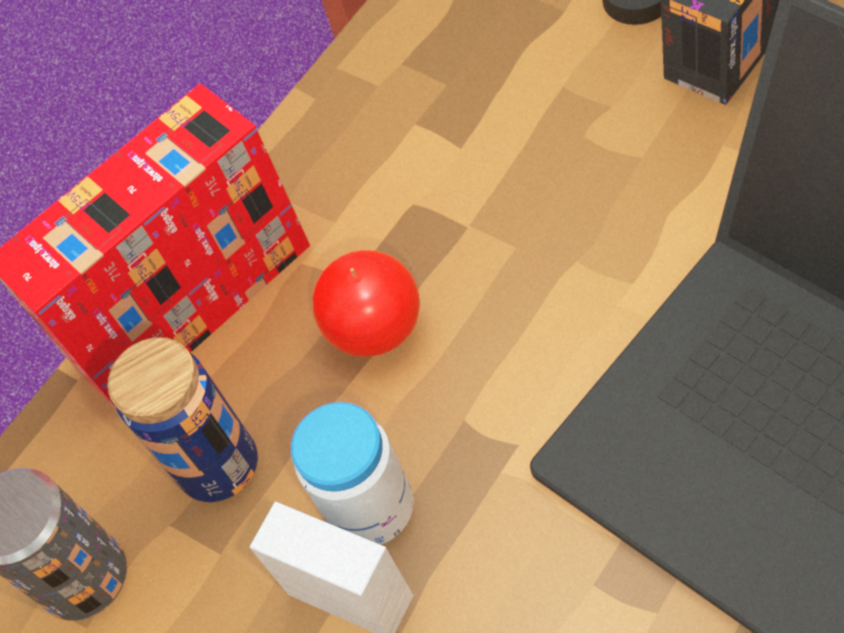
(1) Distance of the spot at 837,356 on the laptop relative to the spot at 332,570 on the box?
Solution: 38.3 cm
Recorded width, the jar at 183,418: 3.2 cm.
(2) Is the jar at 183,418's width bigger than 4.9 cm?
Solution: no
